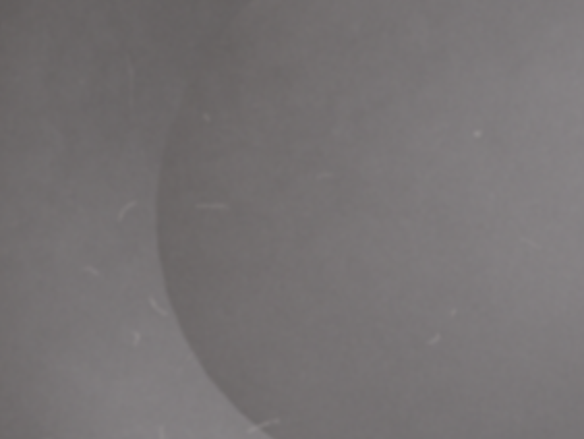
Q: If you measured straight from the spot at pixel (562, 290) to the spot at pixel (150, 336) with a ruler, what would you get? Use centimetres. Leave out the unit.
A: 8.1
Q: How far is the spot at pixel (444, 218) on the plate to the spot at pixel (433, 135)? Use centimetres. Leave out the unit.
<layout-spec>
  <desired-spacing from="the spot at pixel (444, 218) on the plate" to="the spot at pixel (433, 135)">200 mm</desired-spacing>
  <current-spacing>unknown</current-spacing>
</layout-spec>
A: 1.6
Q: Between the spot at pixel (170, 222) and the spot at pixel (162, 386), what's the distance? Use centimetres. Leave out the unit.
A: 3.4
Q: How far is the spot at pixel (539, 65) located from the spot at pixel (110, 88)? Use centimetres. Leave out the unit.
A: 7.5
